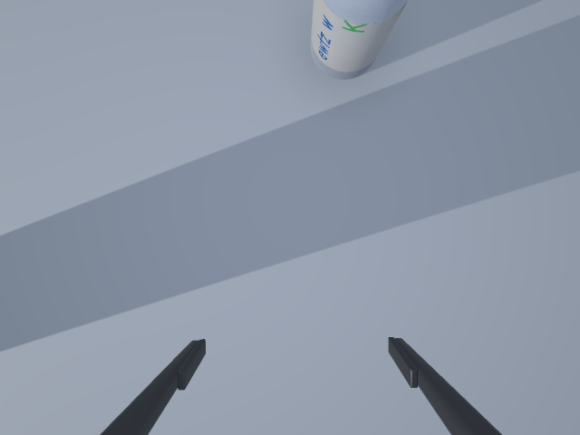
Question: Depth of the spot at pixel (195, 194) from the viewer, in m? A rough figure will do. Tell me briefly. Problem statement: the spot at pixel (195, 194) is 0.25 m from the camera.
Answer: Depth: 0.25 m.

